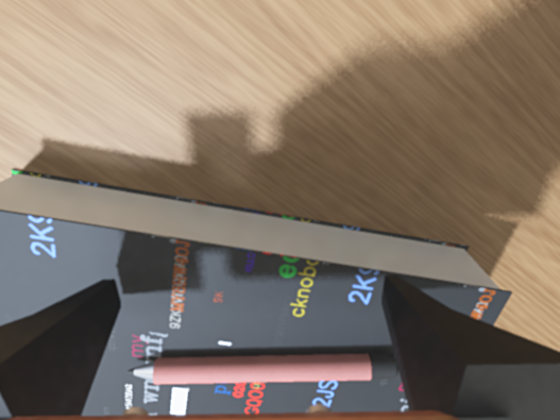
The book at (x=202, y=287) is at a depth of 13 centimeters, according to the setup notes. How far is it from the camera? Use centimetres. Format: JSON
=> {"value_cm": 13}
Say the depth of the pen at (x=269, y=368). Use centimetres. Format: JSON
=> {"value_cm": 13.7}
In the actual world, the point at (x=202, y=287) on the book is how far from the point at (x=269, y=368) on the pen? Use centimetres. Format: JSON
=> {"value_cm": 4.1}
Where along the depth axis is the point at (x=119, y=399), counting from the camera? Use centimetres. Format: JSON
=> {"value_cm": 15.5}
